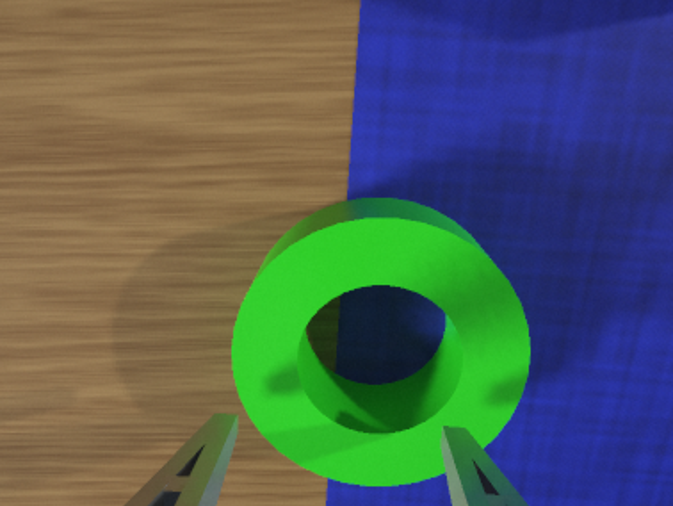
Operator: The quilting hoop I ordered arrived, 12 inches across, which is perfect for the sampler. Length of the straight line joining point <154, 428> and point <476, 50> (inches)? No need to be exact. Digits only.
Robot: 4
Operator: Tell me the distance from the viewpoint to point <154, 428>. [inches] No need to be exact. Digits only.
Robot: 5
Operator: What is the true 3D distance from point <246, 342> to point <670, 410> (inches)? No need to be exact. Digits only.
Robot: 4
